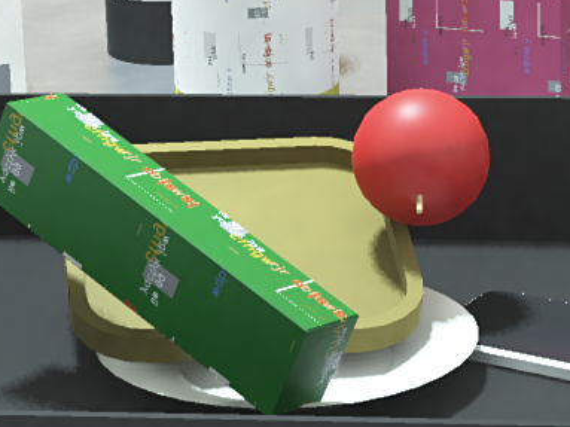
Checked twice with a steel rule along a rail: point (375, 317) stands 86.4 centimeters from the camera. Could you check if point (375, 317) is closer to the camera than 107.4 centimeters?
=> yes
